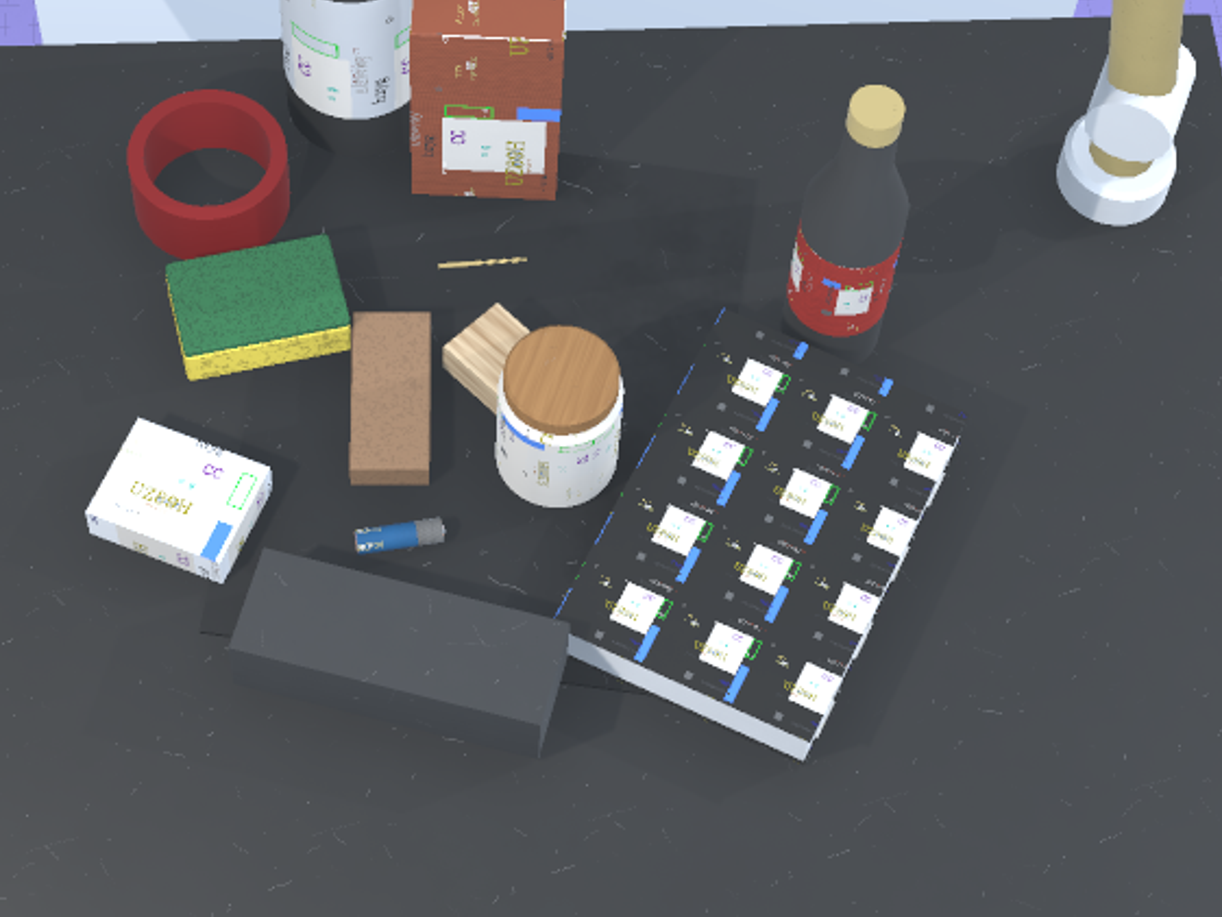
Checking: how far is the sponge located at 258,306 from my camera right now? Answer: 6 ft
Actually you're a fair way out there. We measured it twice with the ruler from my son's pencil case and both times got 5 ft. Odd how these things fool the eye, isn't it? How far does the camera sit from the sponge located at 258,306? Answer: 5 ft
